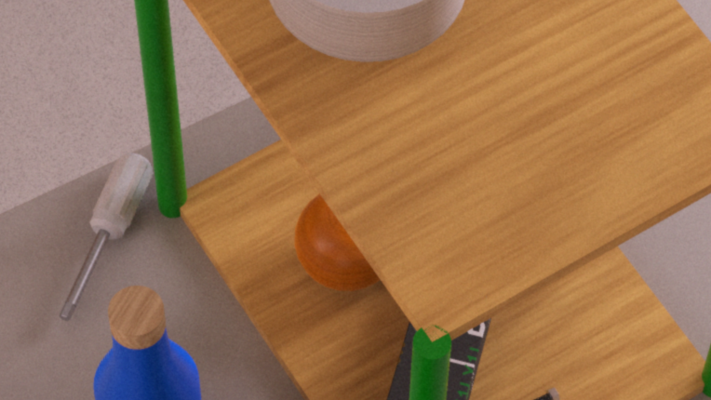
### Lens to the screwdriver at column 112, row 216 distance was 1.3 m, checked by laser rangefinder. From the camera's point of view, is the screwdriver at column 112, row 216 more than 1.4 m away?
no

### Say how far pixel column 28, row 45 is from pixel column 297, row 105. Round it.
about 1.2 m

